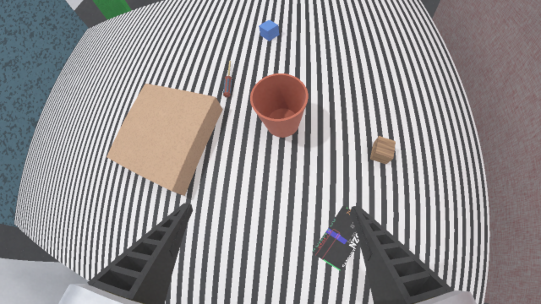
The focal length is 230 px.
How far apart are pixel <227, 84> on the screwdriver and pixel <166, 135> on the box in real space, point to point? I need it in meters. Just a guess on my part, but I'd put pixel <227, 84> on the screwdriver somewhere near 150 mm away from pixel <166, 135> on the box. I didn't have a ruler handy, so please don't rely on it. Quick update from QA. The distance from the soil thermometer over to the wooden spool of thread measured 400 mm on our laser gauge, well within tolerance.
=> 0.149 metres
